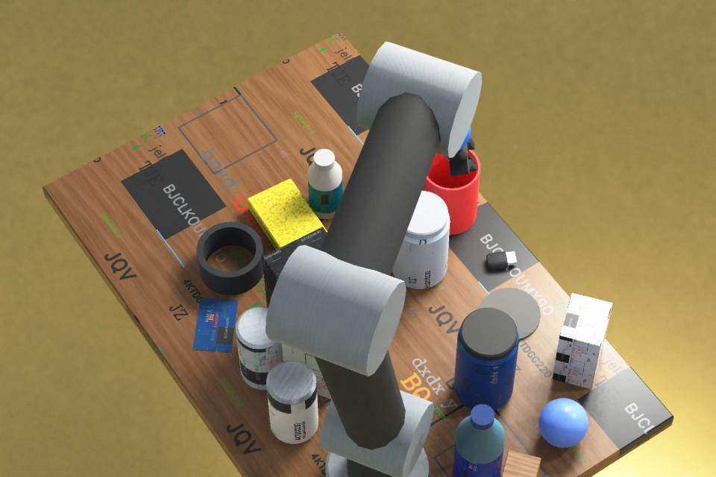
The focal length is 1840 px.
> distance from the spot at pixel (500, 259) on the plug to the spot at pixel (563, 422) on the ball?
Looks like 0.3 m.
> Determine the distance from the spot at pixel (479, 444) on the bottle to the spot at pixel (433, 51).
About 1.85 m apart.
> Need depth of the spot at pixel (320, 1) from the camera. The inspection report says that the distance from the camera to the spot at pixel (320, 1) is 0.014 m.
0.014 m can't be right. It looks like about 4.13 m.
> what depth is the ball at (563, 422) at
It's 2.44 m away.
